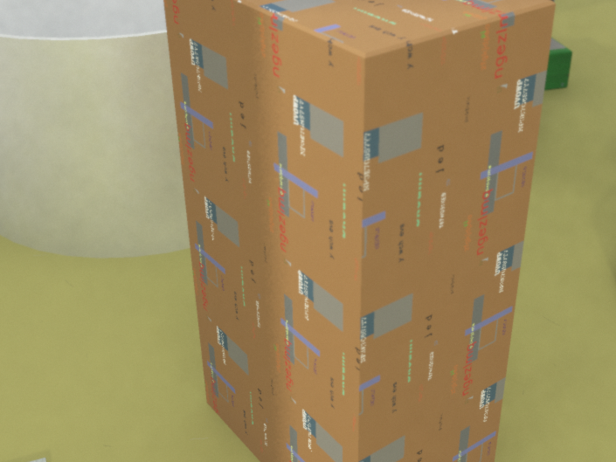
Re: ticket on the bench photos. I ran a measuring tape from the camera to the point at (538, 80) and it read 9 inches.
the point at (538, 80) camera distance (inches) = 9
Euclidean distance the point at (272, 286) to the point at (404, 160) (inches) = 2.8
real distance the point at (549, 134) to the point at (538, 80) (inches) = 13.2
